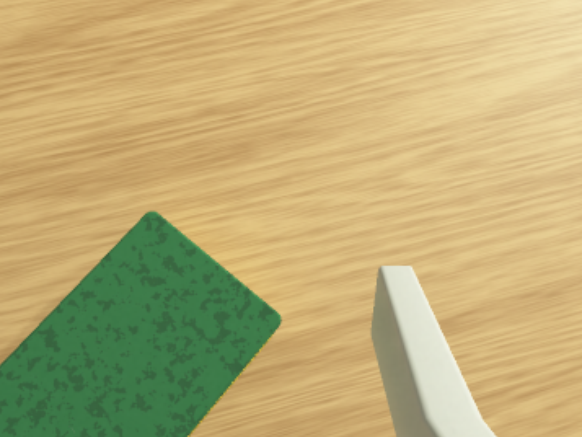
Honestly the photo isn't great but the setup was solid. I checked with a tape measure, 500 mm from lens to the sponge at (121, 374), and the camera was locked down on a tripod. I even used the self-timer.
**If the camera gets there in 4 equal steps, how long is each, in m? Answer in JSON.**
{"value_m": 0.125}

